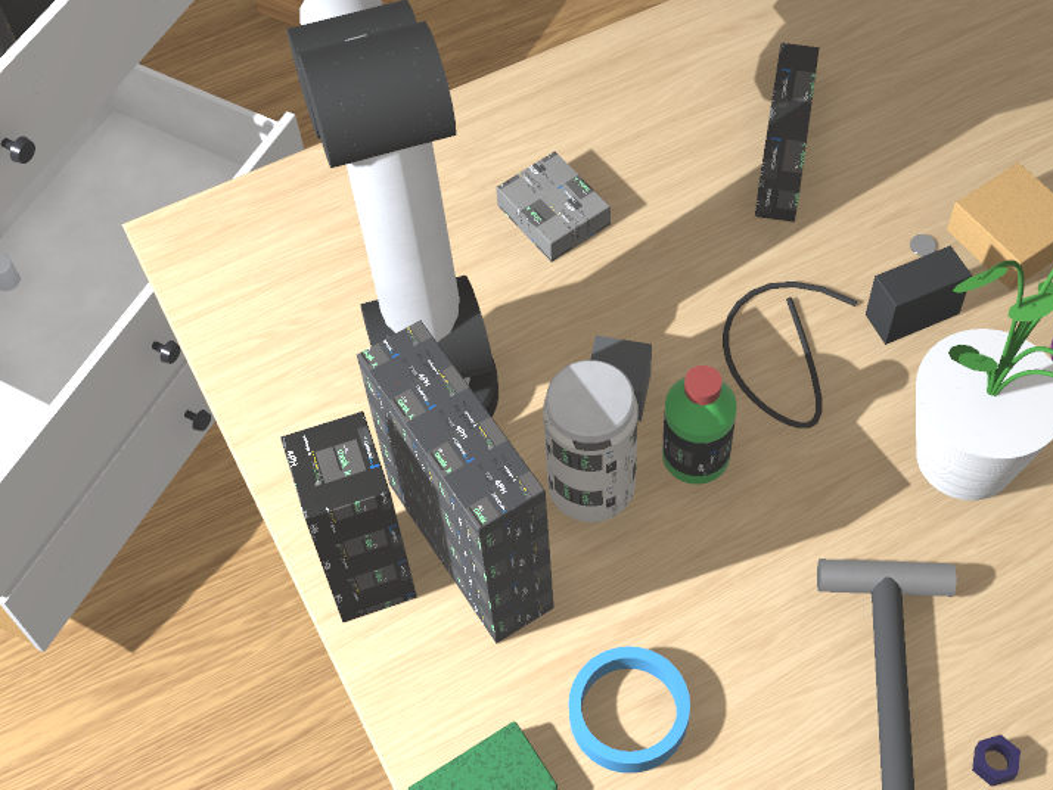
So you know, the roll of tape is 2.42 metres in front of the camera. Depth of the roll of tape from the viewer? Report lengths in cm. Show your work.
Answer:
Depth ~ 242.0 cm (from the question)
There's nothing to calculate: the depth is 242.0 cm.
